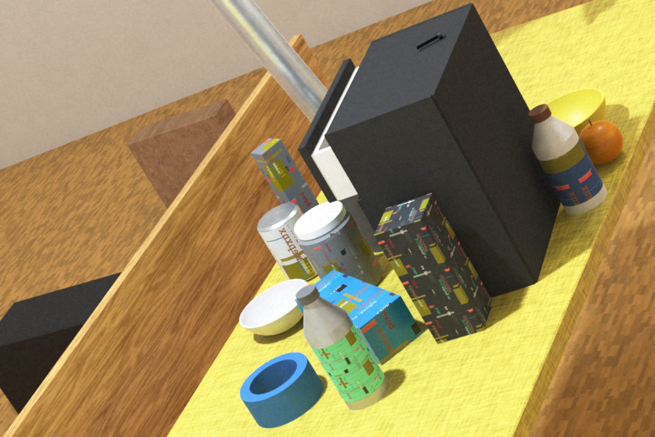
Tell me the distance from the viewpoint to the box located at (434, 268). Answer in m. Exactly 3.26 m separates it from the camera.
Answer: 3.26
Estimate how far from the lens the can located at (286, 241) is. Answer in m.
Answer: 3.77
